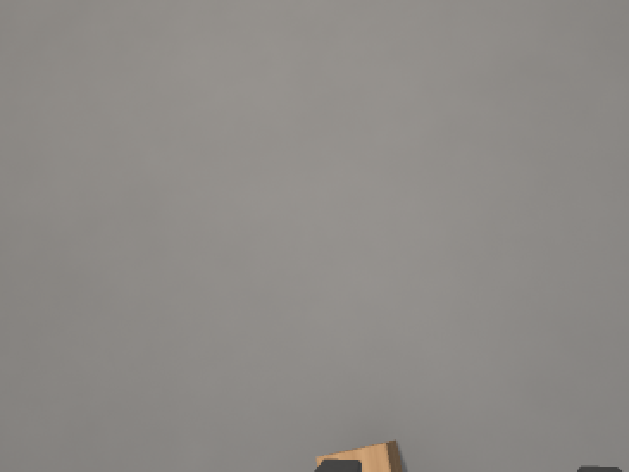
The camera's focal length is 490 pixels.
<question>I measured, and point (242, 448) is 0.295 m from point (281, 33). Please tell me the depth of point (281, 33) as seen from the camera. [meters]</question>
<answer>0.393</answer>
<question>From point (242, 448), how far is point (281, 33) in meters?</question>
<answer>0.295</answer>
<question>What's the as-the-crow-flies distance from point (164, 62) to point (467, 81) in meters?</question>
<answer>0.229</answer>
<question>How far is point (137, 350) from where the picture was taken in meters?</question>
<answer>0.332</answer>
